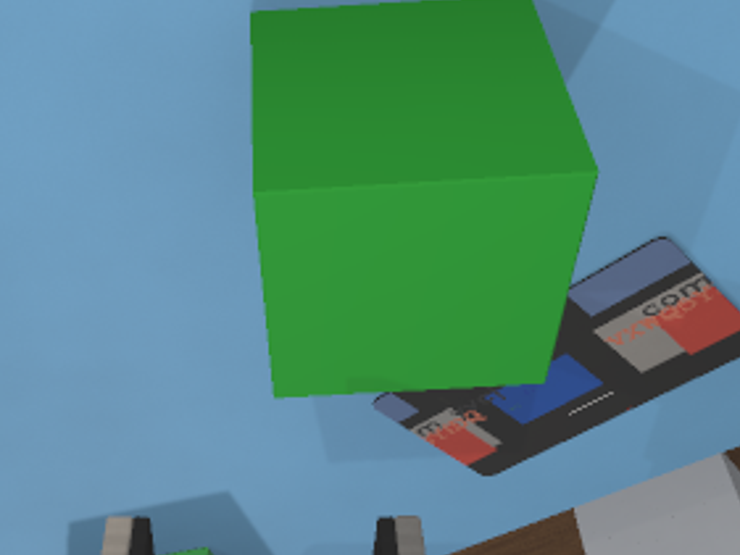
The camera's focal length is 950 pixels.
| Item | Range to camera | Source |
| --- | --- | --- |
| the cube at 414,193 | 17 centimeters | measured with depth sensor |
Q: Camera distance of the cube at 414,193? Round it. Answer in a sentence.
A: You said it's 17 centimeters.
